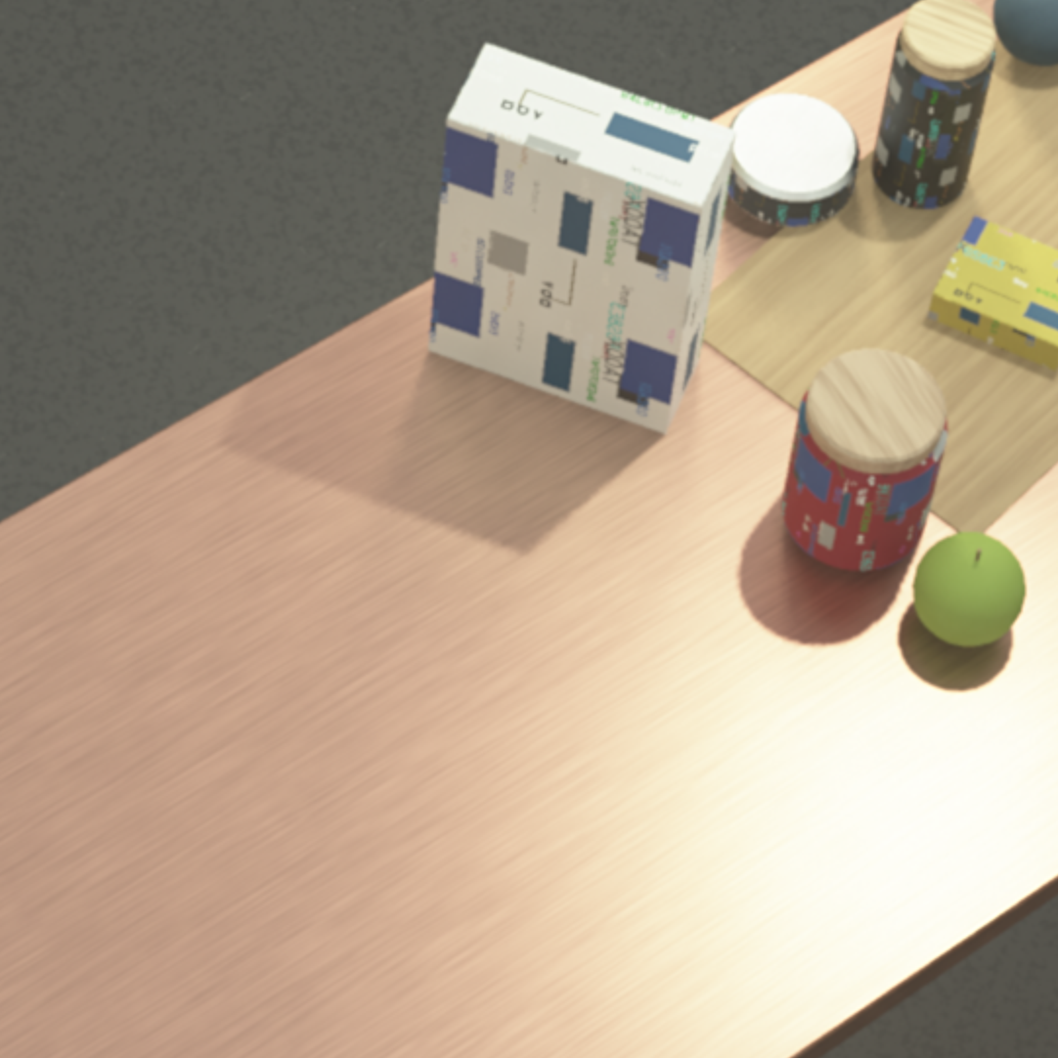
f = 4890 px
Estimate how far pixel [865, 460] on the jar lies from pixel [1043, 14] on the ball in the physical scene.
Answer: about 0.42 m
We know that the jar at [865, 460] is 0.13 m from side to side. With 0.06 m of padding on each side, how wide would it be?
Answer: 0.25 m
